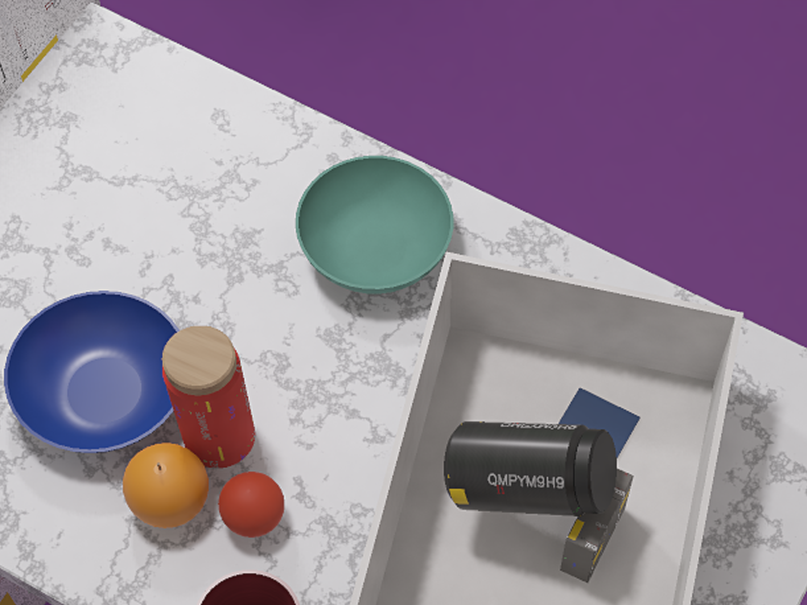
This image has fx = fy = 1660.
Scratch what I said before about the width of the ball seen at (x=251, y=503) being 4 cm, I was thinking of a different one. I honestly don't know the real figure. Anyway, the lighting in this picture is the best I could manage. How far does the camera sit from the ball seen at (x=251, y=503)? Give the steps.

True size ~ 5.5 cm
Edges: (228, 527), (274, 481)
Size in the image = sqrt((274 - 228)**2 + (527 - 481)**2) = 65 px
Depth = focal length * true size / size in the image = 1660 * 5.5 / 65 = 140.5 cm
